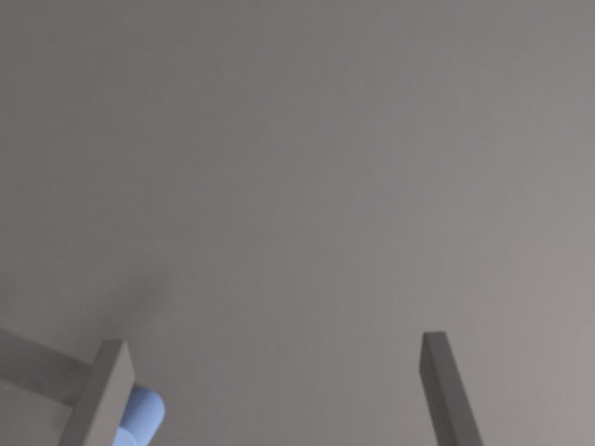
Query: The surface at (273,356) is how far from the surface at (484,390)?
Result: 5.9 in
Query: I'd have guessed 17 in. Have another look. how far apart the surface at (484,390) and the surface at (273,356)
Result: approx 5.9 in
